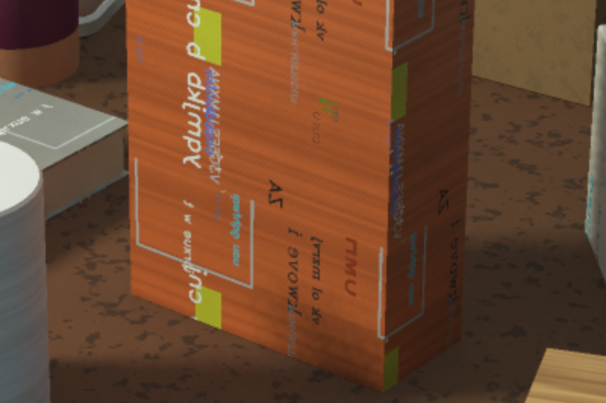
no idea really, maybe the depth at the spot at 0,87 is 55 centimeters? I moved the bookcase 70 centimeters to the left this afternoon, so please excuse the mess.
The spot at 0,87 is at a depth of 100 centimeters.
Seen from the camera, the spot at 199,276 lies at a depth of 89 centimeters.
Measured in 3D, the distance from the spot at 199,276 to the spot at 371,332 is 6 centimeters.
